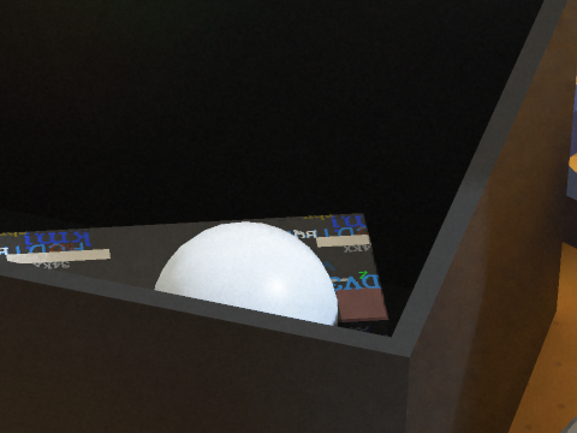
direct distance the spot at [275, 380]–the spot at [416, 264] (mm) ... 285
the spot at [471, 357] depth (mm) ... 1238
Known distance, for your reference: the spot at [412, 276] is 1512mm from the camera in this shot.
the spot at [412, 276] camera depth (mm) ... 1512
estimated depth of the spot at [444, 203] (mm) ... 1485
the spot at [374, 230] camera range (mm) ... 1504
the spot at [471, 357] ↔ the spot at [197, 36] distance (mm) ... 231
